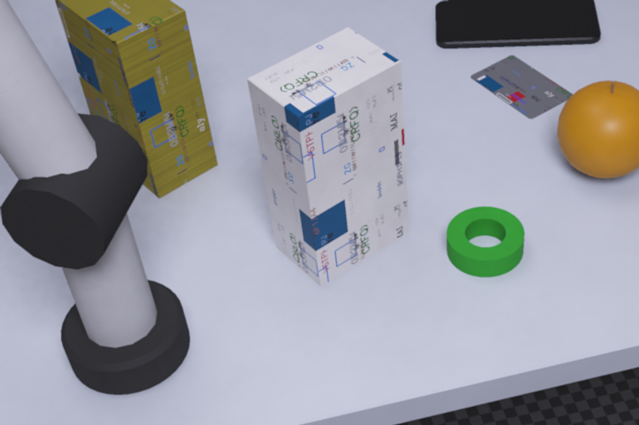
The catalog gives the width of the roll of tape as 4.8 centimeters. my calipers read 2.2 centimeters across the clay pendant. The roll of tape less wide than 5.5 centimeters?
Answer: yes
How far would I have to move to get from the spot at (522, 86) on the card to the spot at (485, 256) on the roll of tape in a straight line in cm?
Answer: It comes to 19.7 centimeters.
